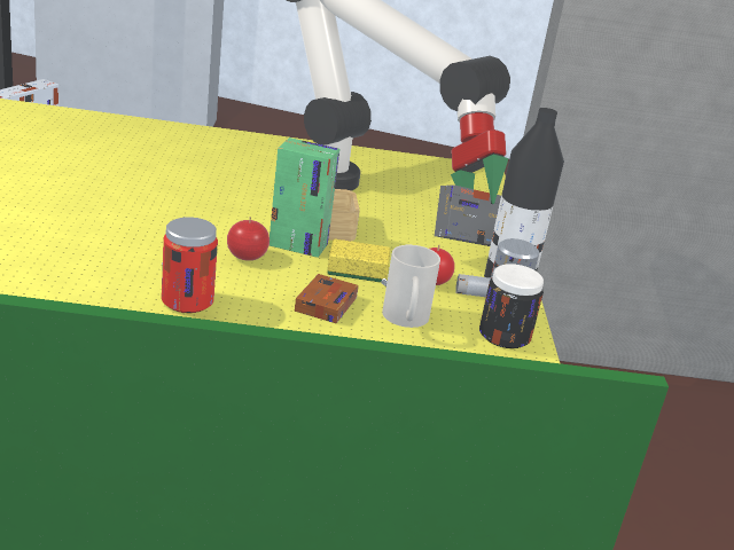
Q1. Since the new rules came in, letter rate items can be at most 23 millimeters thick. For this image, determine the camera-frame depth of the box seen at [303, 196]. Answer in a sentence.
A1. The z-distance from the camera to the box seen at [303, 196] is 1599 millimeters.

